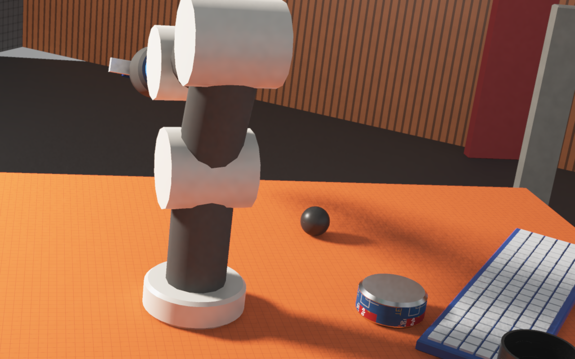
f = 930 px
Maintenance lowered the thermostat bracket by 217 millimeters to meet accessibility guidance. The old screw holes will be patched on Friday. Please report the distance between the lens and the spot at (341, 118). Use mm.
4829 millimeters.

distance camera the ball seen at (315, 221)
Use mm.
1320 millimeters.

